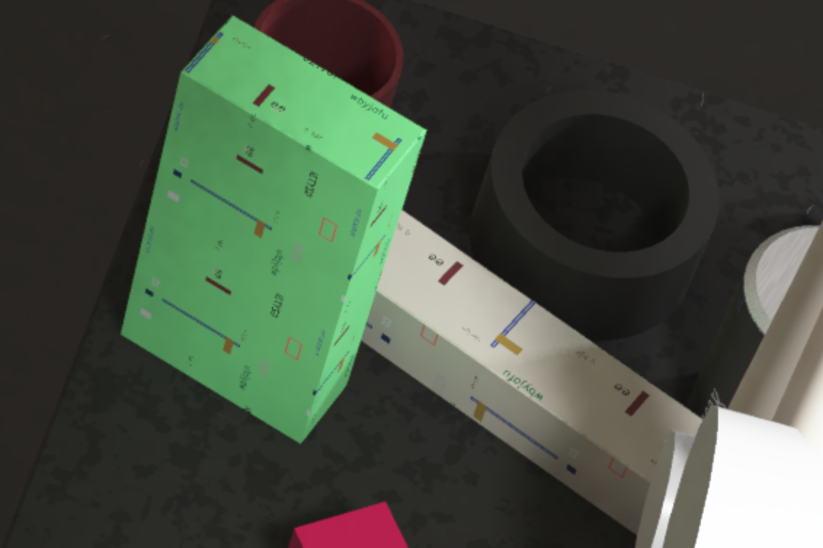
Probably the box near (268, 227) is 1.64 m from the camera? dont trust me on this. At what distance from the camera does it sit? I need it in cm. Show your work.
True size ≈ 9.7 cm
Opposite edges: (153, 194), (382, 266)
Size in the image = √((382 - 153)² + (266 - 194)²) = 240 px
Focal length ≈ 3690 px
Depth = focal length × true size / size in the image = 3690 × 9.7 / 240 = 149.1 cm
